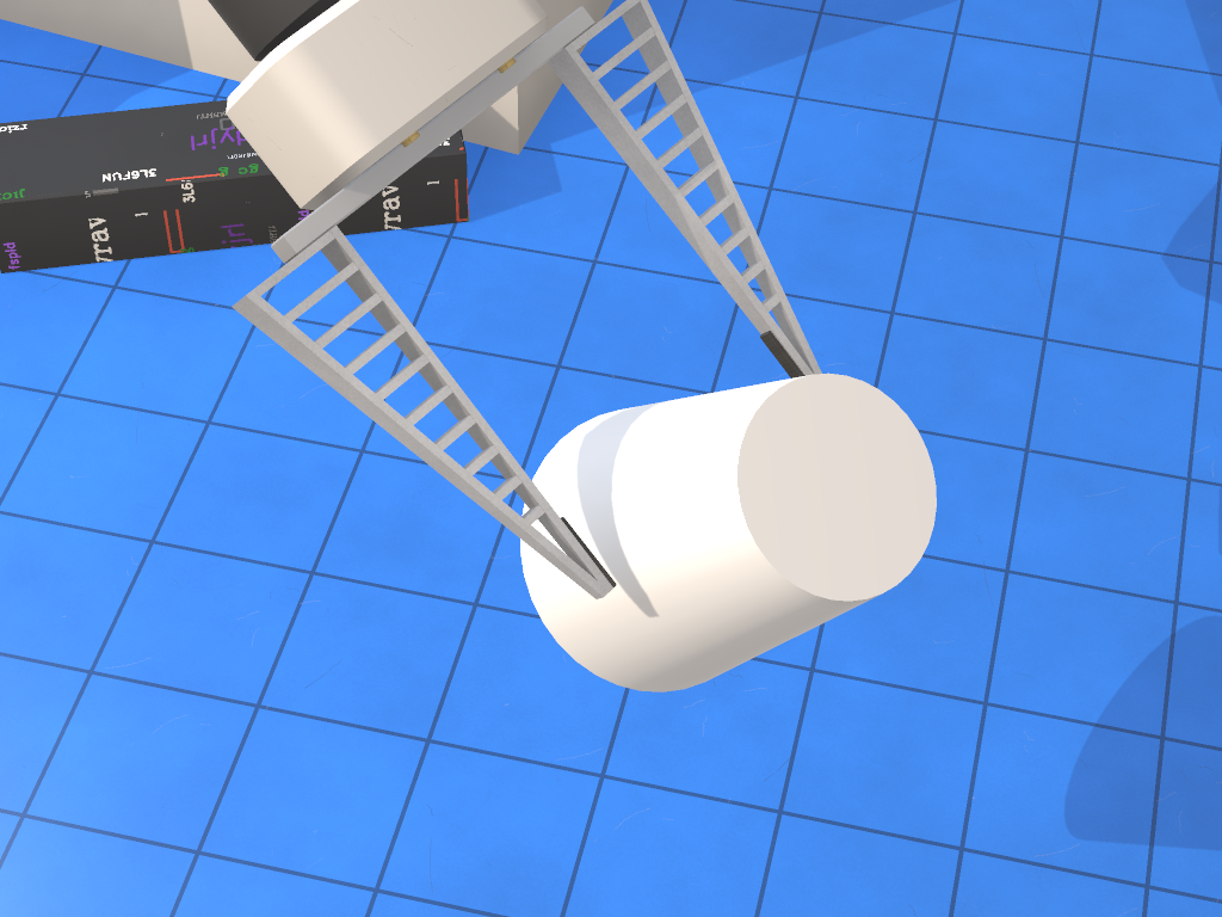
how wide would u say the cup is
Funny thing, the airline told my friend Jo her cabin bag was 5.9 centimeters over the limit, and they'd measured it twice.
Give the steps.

Distance from the camera ≈ 62.5 cm
Endpoints: (668, 401), (787, 641)
Span in pixels = √((787 - 668)² + (641 - 401)²) = 268 px
Focal length ≈ 2450 px
Real span = distance from the camera · span in pixels / focal length = 62.5 · 268 / 2450 = 6.8 cm
